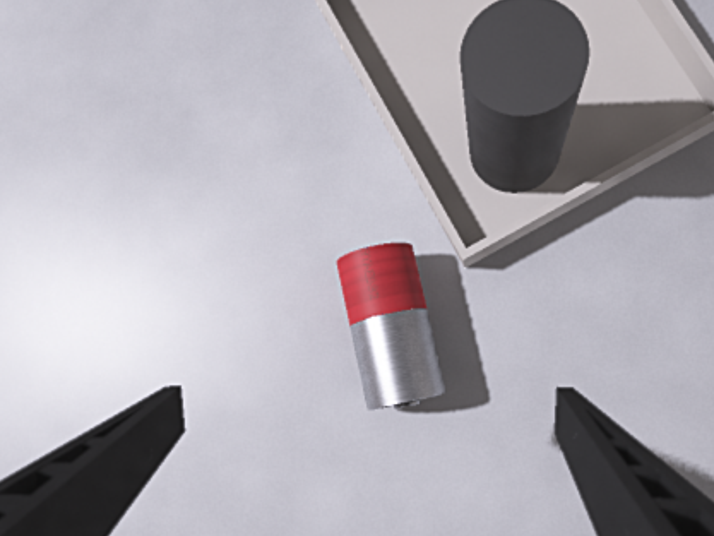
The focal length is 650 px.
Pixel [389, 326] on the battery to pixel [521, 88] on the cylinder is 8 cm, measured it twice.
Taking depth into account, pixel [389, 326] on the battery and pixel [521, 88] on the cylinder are 8 cm apart.
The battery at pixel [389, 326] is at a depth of 20 cm.
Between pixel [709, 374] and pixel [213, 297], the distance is 17 cm.
